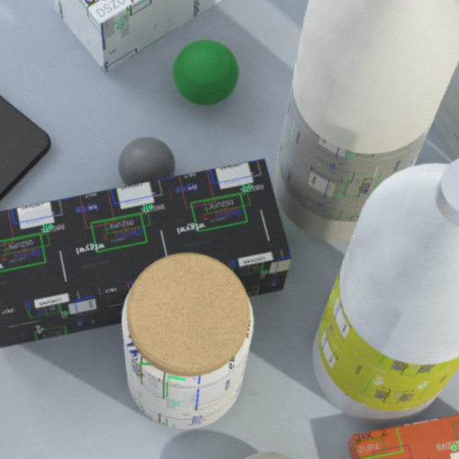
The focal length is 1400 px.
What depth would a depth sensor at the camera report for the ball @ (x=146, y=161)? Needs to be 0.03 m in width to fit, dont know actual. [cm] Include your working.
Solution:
True span ≈ 3.8 cm
Opposite edges: (118, 164), (172, 153)
Apparent span = √((172 - 118)² + (164 - 153)²) = 55 px
Distance from the camera = focal length · true span / apparent span = 1400 · 3.8 / 55 = 96.7 cm
